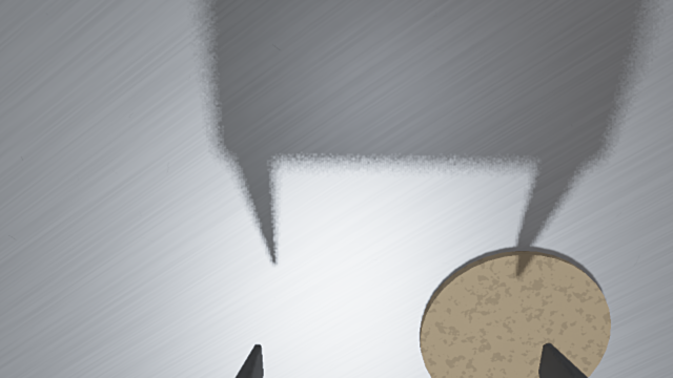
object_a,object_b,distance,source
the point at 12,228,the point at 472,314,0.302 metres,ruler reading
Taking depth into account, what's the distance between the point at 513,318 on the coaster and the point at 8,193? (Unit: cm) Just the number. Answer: 33
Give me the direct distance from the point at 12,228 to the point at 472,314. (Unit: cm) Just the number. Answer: 30.2
